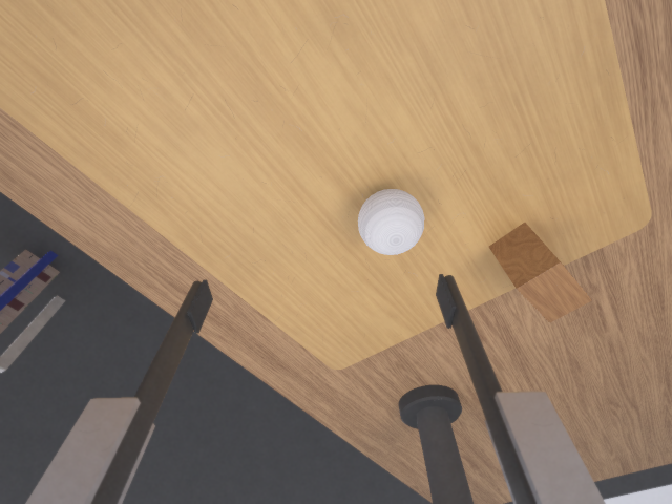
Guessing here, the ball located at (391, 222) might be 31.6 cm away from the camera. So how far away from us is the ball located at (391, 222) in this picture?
Estimated at 27.2 cm.
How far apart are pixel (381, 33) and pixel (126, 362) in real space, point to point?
Just about 220 cm.
